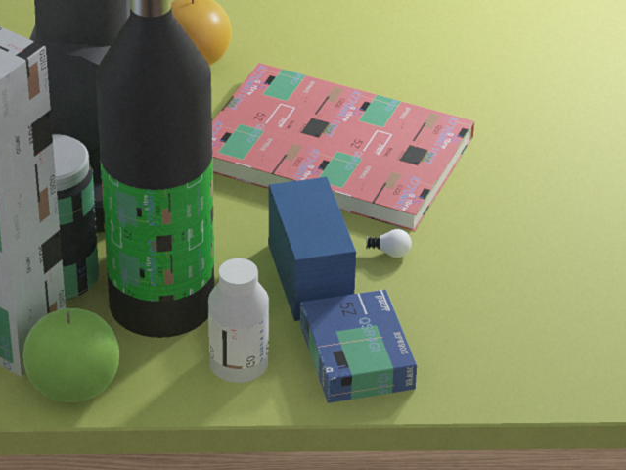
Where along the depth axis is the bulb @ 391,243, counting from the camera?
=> 1.8 m
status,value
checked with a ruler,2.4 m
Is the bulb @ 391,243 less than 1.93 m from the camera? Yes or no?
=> No
